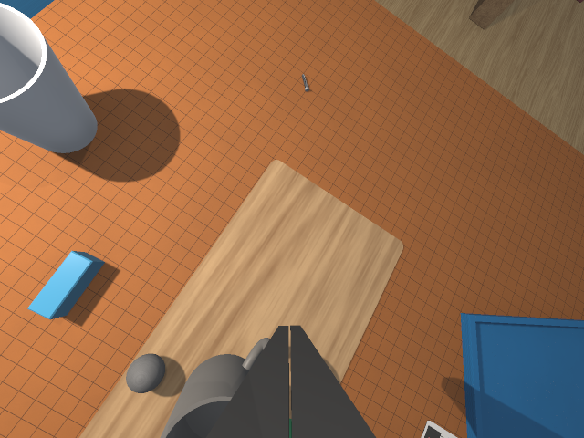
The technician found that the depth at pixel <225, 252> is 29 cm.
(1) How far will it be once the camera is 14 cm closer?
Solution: 15 cm.
